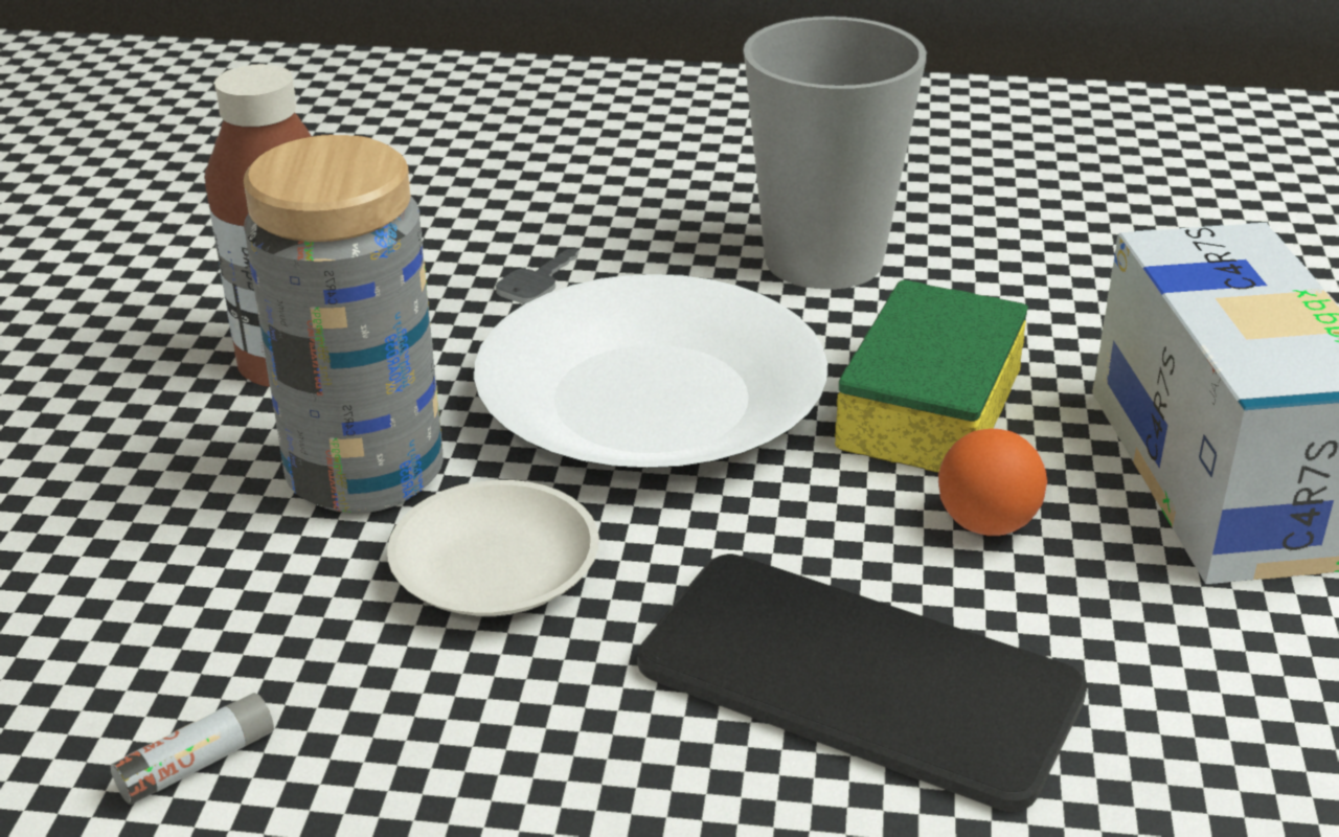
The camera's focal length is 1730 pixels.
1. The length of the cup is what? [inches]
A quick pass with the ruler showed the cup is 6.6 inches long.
6.6
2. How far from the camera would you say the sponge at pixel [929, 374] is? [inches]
36.3
